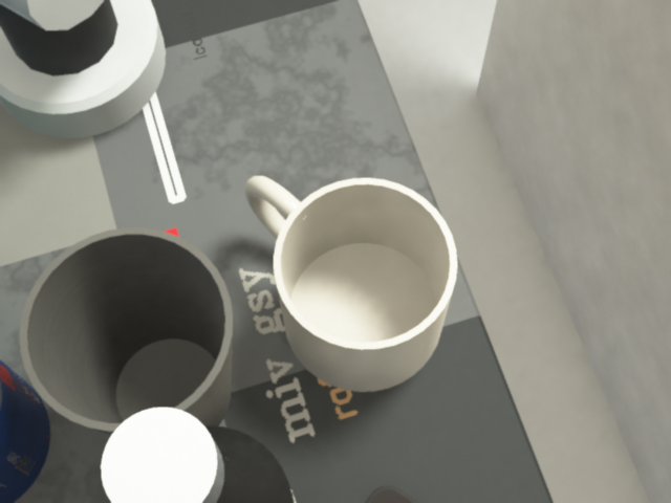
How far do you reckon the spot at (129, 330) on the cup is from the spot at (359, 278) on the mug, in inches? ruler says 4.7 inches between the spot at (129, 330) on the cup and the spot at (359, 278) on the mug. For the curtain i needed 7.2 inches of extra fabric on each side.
4.7 inches
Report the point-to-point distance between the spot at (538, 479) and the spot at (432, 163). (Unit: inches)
37.9 inches
